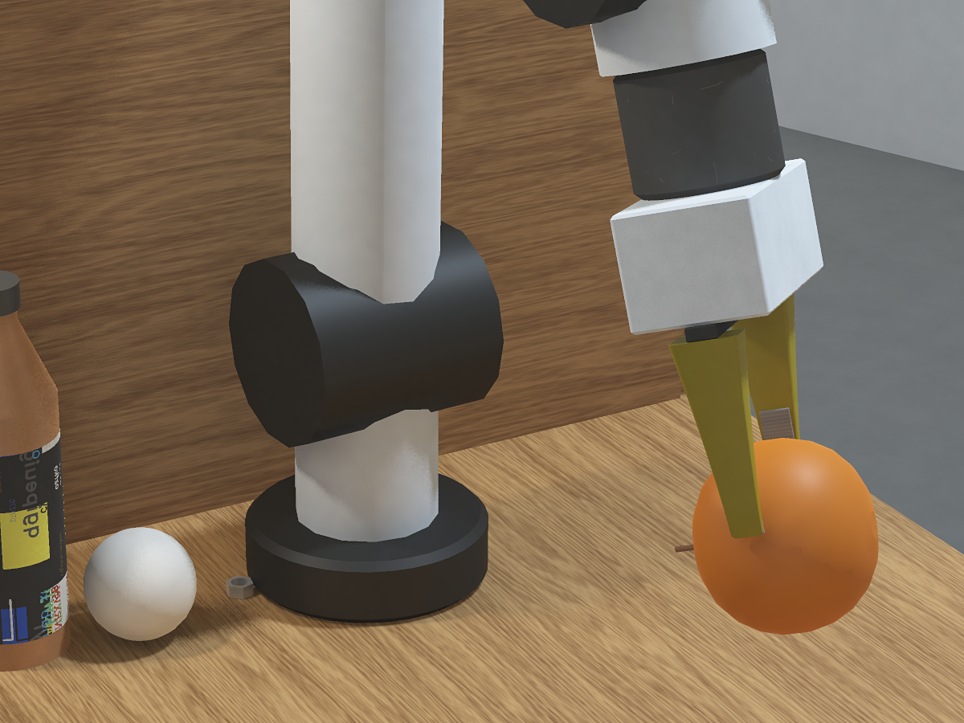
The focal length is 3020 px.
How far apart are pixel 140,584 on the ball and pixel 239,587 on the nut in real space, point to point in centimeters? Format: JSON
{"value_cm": 8}
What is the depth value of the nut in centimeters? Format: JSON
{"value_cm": 156}
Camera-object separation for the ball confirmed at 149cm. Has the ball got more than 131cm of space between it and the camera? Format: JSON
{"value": true}
